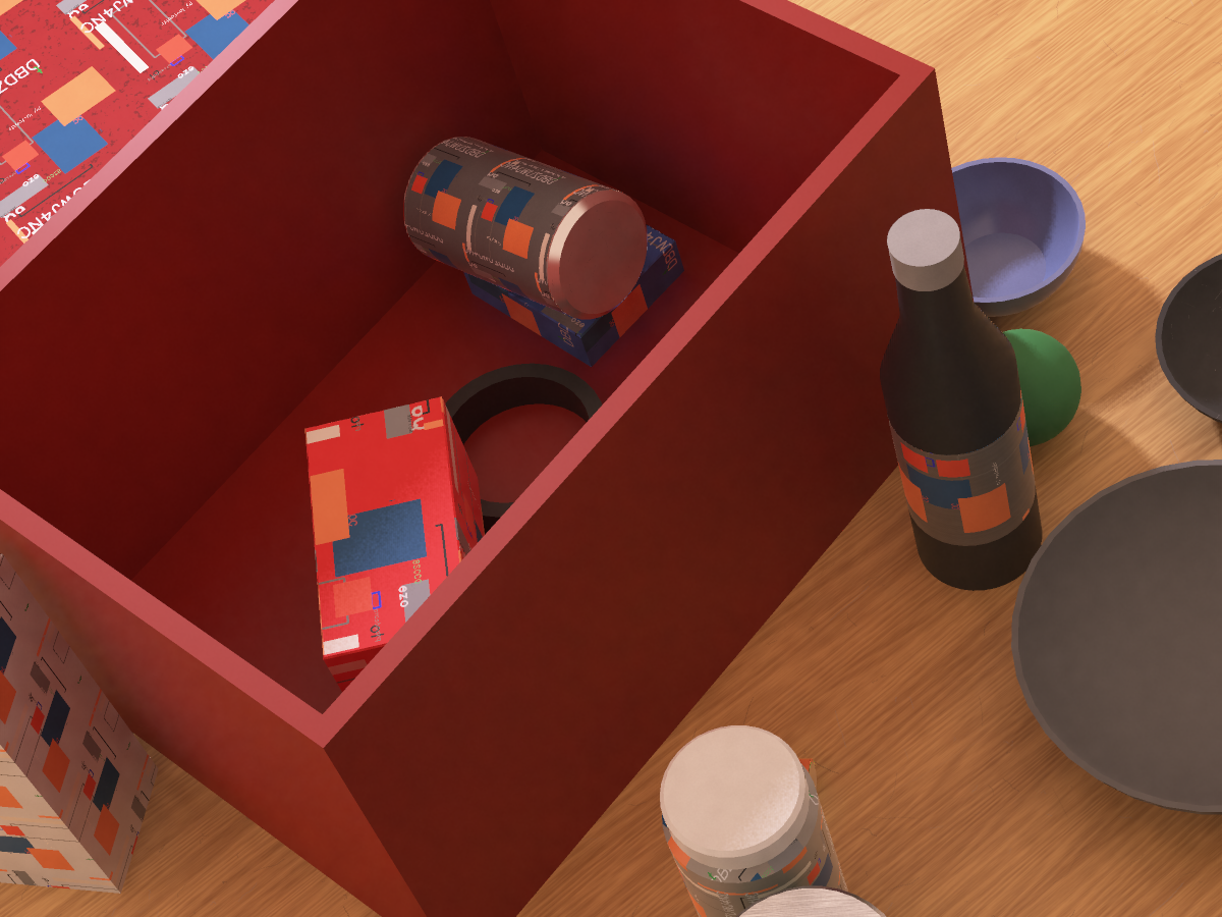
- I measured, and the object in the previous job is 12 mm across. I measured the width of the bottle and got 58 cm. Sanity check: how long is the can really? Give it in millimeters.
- Around 132 mm
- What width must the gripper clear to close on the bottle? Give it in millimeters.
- I think there's been a mix-up: it looks like 58 mm, not 58 cm.
